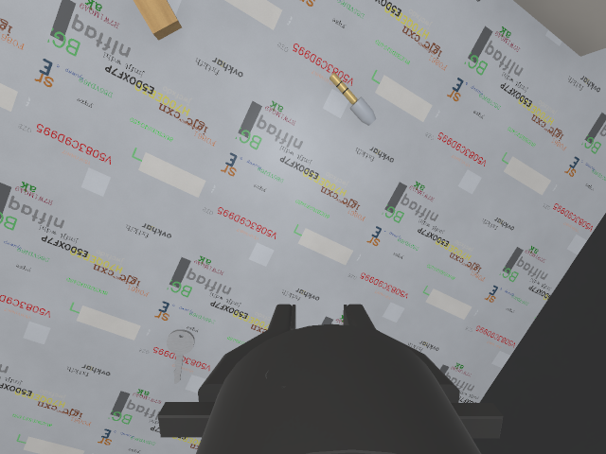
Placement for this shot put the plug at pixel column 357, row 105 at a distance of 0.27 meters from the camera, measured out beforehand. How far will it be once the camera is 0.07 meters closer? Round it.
0.2 meters
